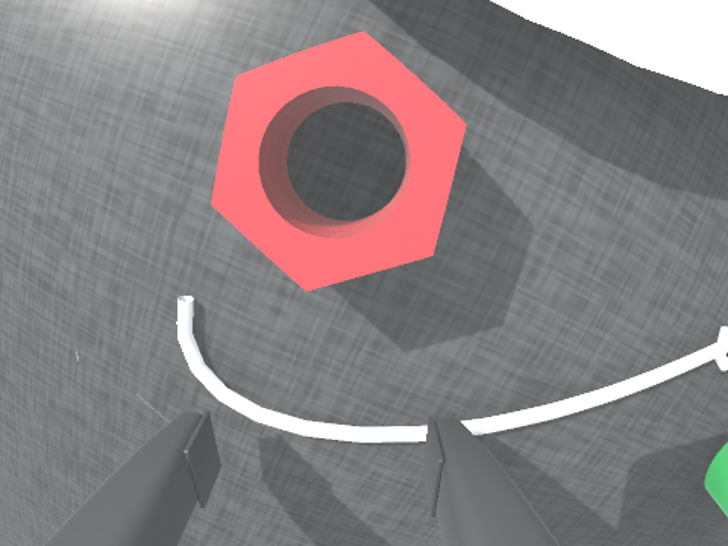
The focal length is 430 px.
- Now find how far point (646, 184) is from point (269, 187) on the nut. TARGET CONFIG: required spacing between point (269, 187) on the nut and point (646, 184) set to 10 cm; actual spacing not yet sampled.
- 8.3 cm
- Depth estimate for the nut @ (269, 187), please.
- 7.3 cm
